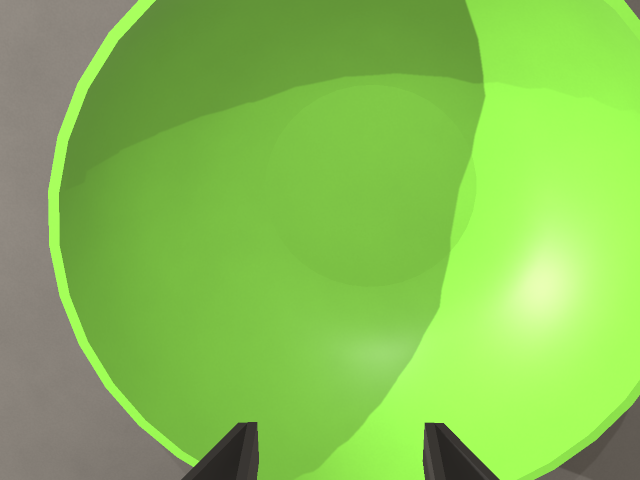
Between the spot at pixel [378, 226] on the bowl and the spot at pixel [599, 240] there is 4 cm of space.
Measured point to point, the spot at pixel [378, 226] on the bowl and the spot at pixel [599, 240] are 4 cm apart.
